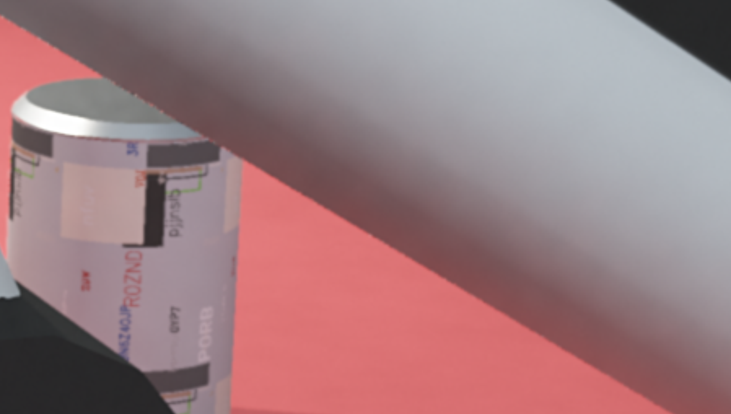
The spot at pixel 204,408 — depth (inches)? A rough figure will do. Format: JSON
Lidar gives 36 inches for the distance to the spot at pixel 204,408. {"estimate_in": 36}
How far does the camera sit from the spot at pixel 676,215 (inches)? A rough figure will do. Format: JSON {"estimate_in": 25}
